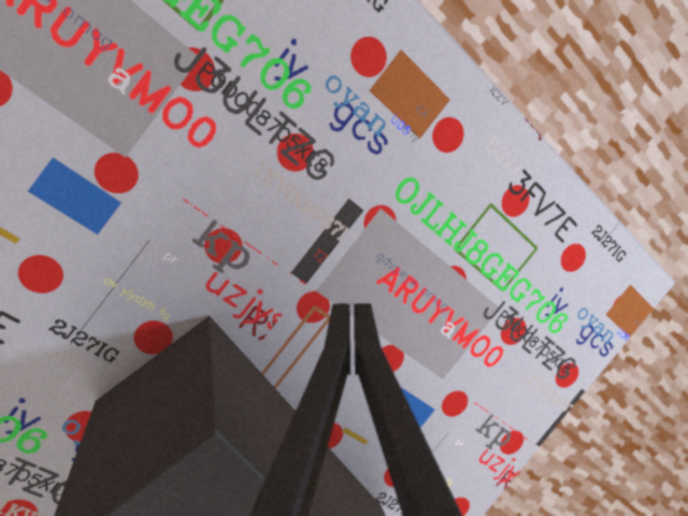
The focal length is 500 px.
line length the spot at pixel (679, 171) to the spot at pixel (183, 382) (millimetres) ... 1651
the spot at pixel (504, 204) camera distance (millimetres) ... 261
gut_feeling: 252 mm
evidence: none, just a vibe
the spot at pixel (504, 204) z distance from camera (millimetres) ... 261
